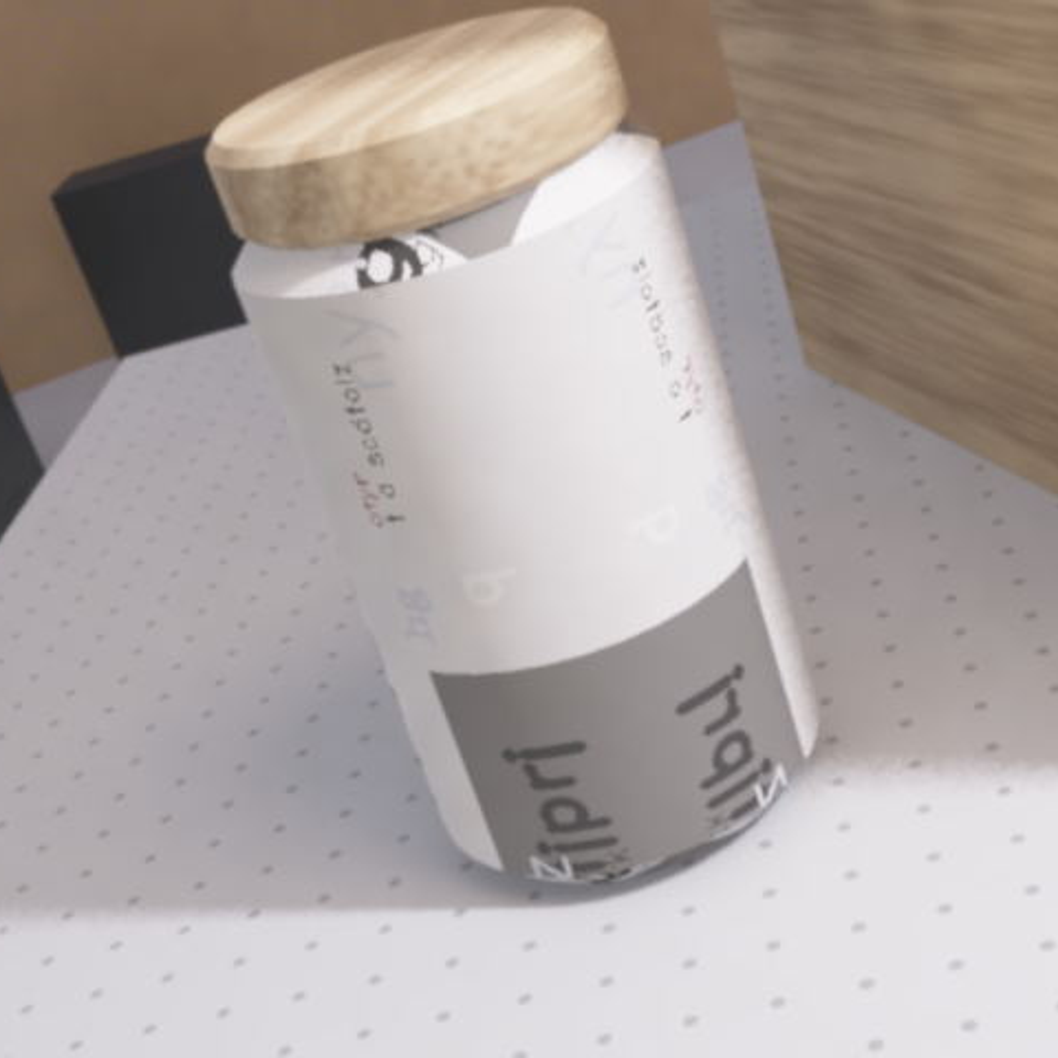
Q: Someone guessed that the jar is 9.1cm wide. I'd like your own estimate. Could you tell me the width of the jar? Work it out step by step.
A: Depth ≈ 29.7 cm
Edges: (330, 521), (725, 389)
Apparent size = √((725 - 330)² + (521 - 389)²) = 416 px
Focal length ≈ 1980 px
True size = depth · apparent size / focal length = 29.7 · 416 / 1980 = 6.2 cm
